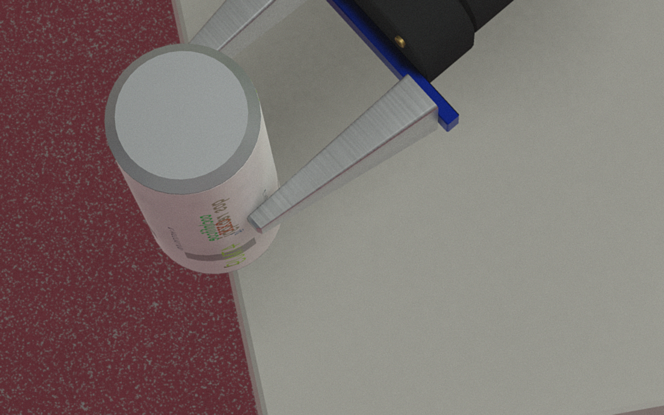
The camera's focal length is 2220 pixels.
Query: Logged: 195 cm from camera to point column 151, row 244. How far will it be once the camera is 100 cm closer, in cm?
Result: Going by the figure you gave, it's 95 cm.
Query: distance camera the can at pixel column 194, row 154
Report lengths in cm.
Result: Relative to the camera, the can at pixel column 194, row 154 sits at a depth of 74 cm.
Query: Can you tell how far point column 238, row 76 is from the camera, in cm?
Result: The distance between the lens and point column 238, row 76 is 75 cm.
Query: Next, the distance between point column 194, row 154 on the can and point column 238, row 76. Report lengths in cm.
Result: The vector from point column 194, row 154 on the can to point column 238, row 76 has a length of 3 cm.
